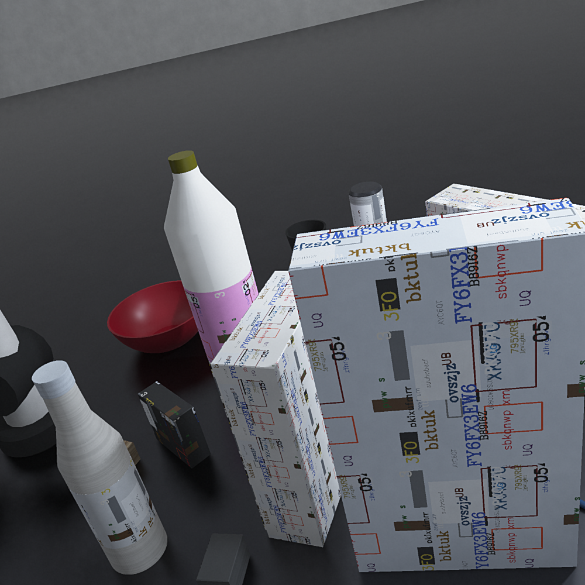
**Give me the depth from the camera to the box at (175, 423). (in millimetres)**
685

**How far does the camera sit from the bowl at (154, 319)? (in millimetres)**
1005

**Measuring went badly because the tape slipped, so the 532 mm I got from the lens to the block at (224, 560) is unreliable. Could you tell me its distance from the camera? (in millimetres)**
566

